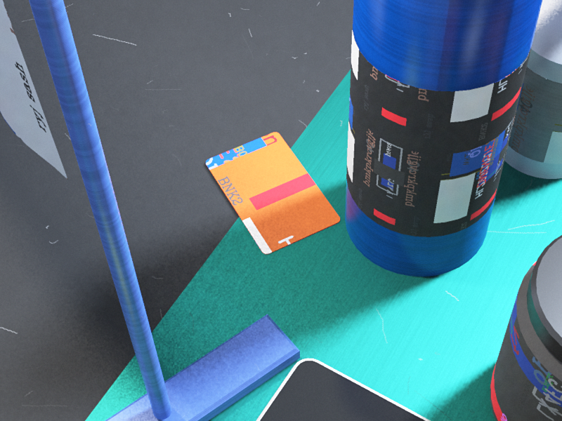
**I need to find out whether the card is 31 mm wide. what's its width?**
~54 mm

